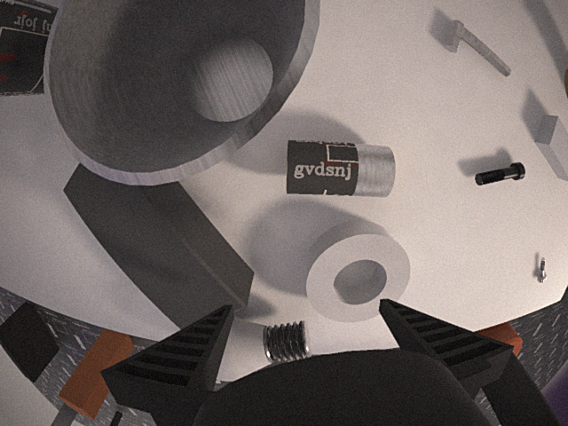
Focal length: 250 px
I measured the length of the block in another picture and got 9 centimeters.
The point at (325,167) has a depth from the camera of 11 centimeters.
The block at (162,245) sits 11 centimeters from the camera.
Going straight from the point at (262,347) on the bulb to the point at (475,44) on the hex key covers 23 centimeters.
